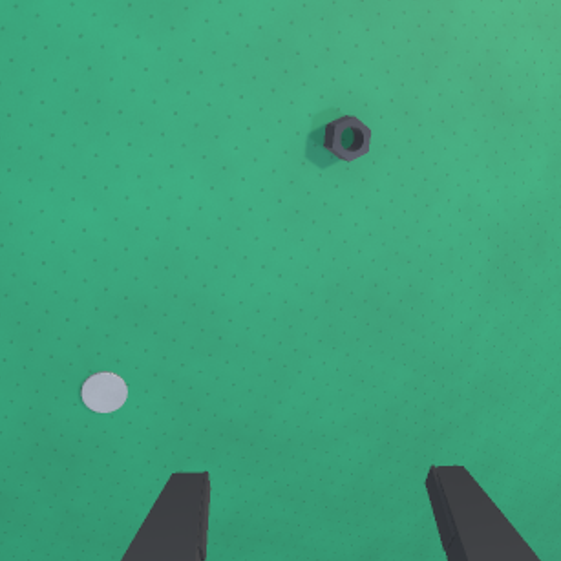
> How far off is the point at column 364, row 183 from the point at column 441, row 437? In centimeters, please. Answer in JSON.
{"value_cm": 20.3}
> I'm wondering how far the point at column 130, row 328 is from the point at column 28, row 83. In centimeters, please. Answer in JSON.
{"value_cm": 12.5}
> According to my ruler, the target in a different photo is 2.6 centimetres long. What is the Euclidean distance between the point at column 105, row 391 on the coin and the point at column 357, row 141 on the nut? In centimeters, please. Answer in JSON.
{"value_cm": 17.7}
